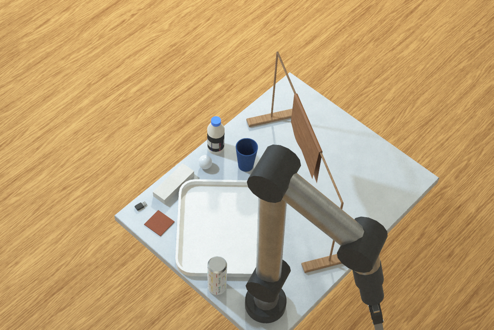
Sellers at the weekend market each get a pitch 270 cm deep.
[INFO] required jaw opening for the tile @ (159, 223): 6 cm
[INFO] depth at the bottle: 265 cm
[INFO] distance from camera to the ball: 266 cm
